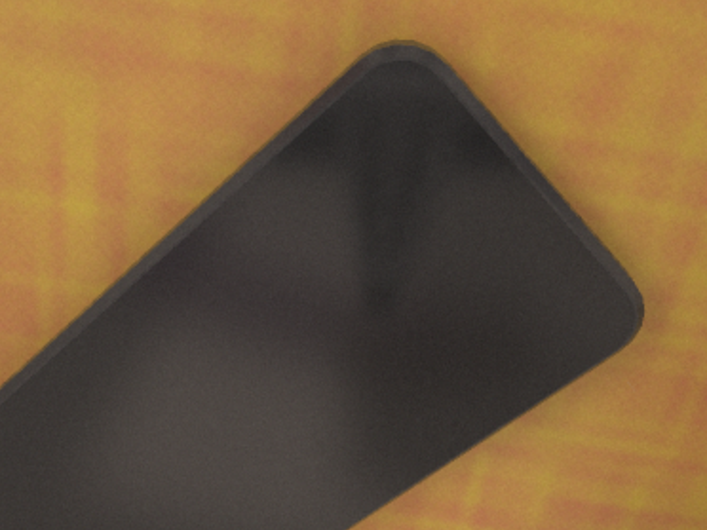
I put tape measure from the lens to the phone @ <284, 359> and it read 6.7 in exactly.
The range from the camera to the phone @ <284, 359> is 6.7 in.
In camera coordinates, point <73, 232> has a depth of 6.7 in.
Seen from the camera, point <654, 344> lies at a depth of 6.9 in.
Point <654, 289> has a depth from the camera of 6.6 in.
